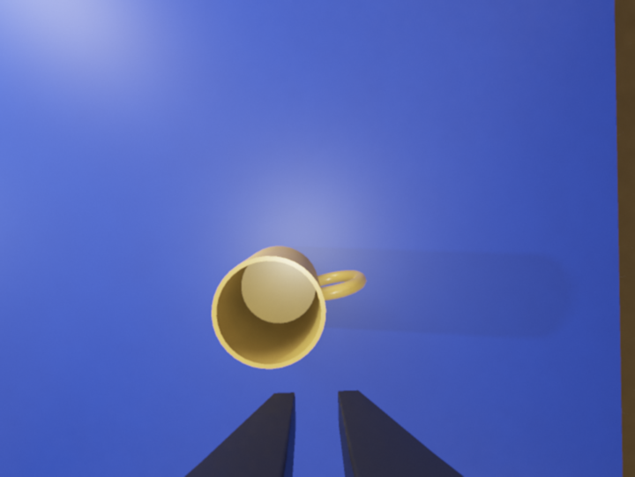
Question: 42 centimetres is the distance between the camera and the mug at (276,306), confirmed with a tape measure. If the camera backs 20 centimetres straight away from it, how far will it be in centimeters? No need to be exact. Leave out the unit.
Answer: 62

